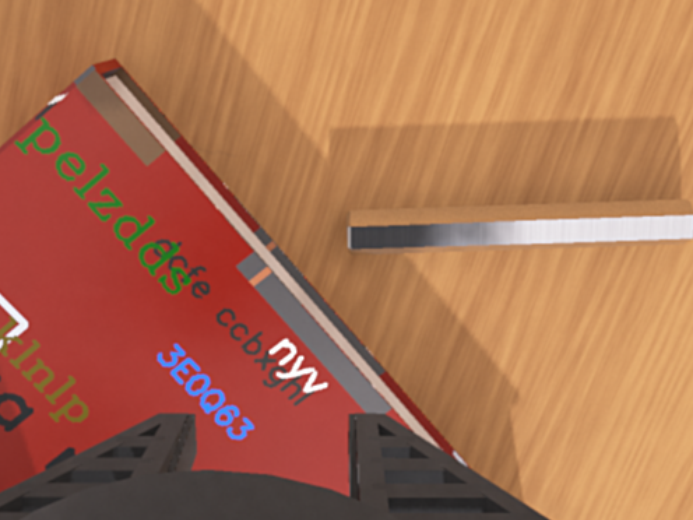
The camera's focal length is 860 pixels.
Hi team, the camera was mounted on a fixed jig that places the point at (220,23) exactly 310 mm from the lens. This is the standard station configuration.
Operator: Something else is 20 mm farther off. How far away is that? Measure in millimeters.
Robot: Going by the figure you gave, it's 330 mm.
